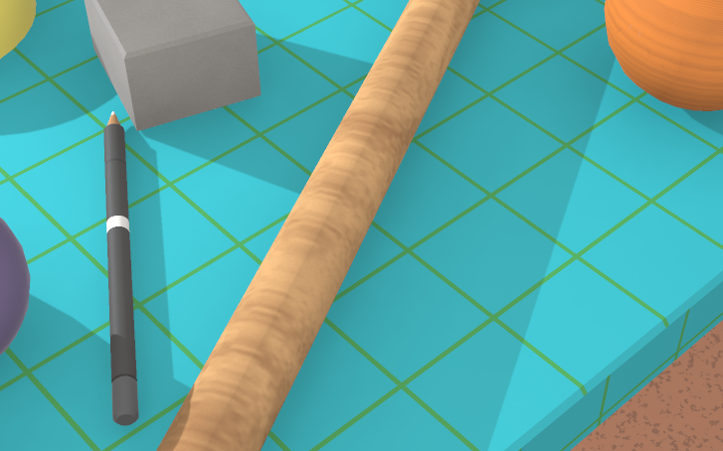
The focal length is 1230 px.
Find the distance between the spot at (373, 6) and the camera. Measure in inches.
Around 19.9 inches.
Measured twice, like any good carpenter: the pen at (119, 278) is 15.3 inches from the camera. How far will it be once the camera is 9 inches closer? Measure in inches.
6.3 inches.
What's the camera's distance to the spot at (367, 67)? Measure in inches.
Around 18.7 inches.
